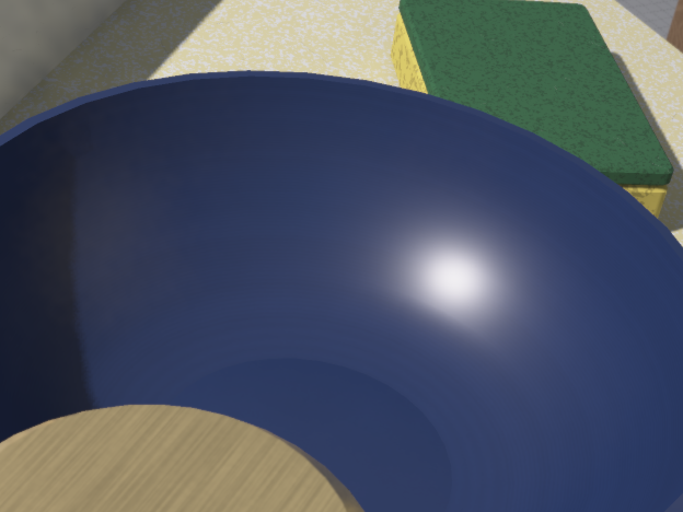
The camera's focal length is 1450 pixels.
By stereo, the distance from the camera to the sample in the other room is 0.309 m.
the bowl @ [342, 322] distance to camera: 0.392 m
